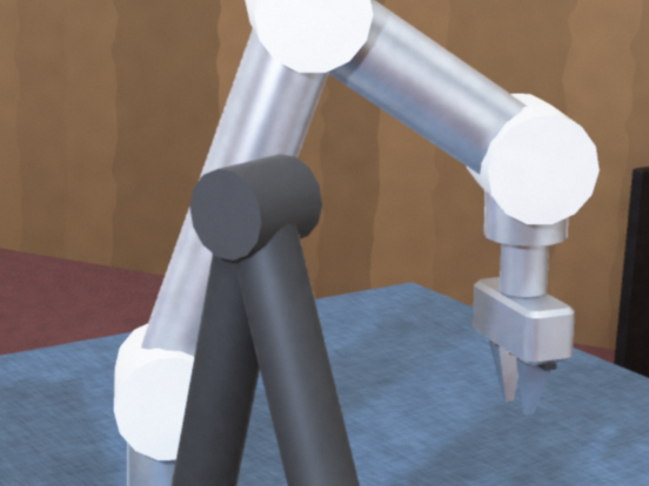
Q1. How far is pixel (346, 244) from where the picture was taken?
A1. 450 cm

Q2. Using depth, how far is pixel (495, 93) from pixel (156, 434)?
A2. 40.8 cm

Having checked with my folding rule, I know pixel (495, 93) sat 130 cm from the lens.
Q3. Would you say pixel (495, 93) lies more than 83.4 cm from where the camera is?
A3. Yes

